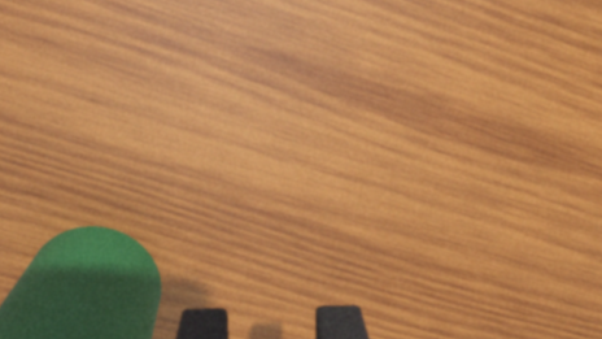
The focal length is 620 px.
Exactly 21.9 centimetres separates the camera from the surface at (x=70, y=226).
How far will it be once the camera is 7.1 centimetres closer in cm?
14.8 centimetres

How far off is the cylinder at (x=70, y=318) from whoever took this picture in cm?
about 16.3 centimetres

